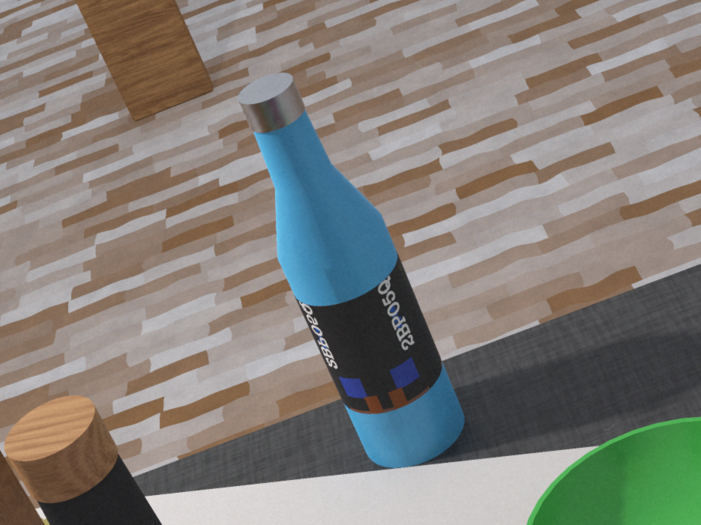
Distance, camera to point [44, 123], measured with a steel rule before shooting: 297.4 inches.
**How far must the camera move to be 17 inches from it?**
280.4 inches

